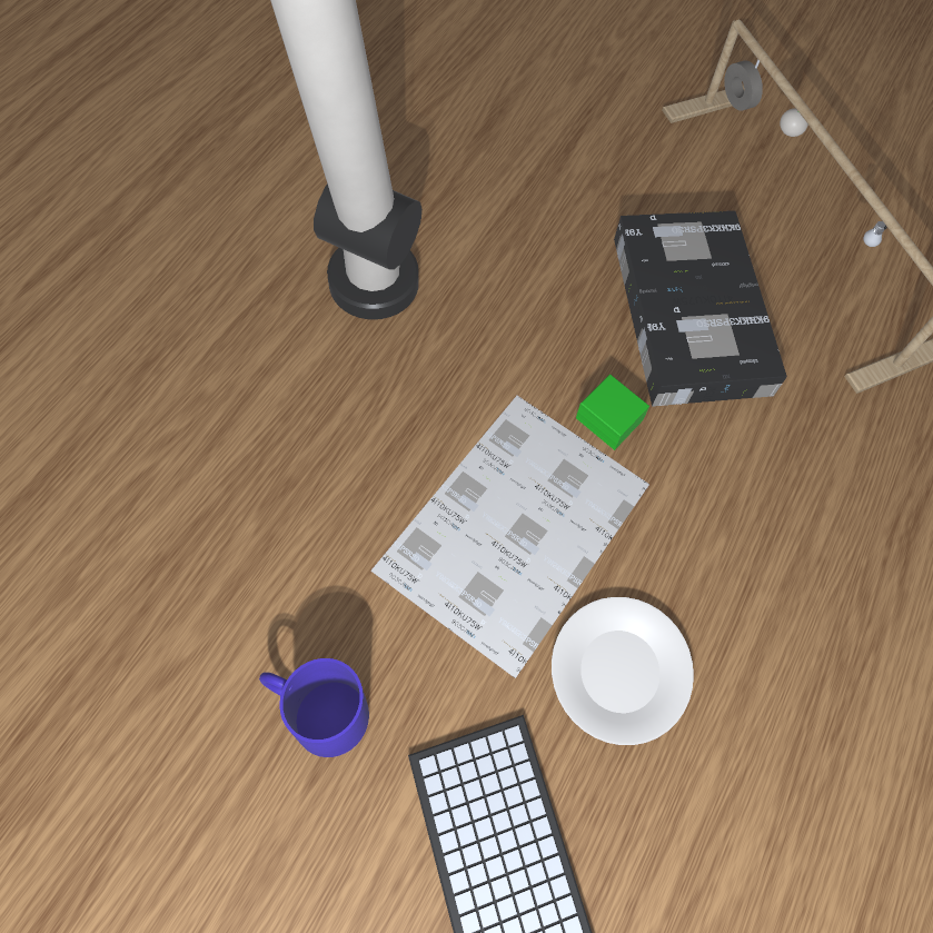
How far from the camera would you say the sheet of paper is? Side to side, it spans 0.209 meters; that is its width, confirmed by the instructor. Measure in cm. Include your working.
True size ≈ 20.9 cm (your figure)
Opposite edges: (446, 480), (582, 581)
Apparent size = √((582 - 446)² + (581 - 480)²) = 169 px
Focal length ≈ 910 px
Distance = focal length × true size / apparent size = 910 × 20.9 / 169 = 112.5 cm
